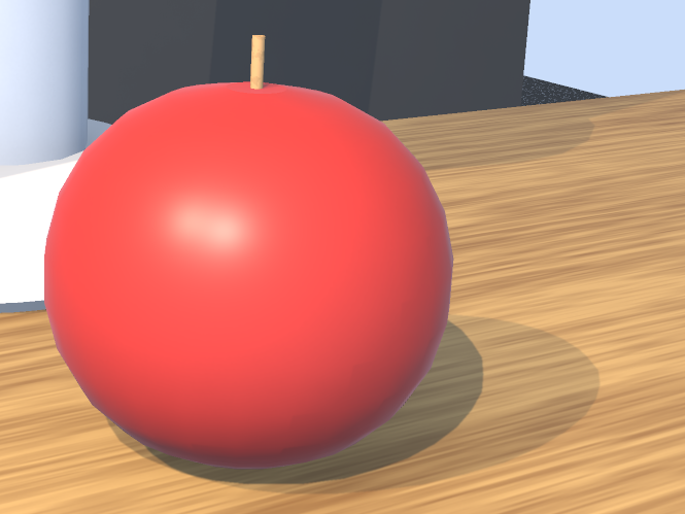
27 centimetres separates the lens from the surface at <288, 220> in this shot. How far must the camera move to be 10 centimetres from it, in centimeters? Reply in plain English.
That comes to 17 centimetres.
